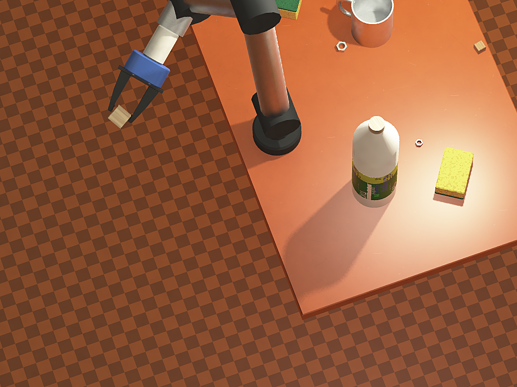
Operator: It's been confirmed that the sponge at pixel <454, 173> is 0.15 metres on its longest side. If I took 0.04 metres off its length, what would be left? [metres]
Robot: 0.11
